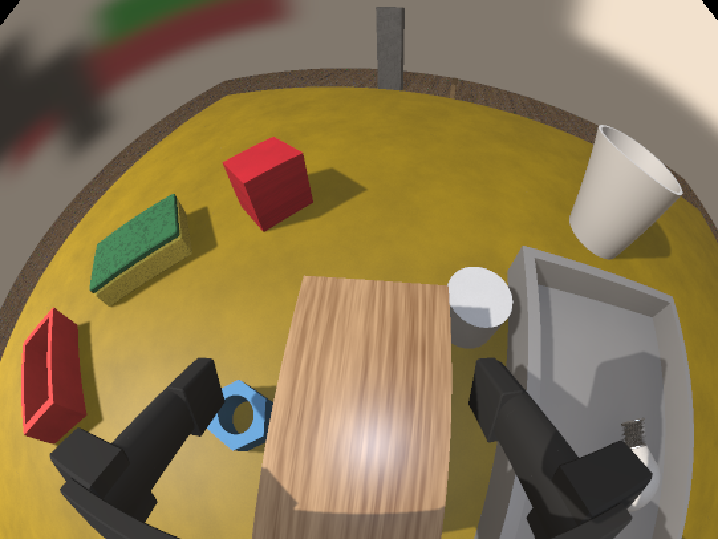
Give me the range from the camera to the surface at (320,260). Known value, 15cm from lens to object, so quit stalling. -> 15cm
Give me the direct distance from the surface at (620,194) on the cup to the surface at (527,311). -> ~10.1cm
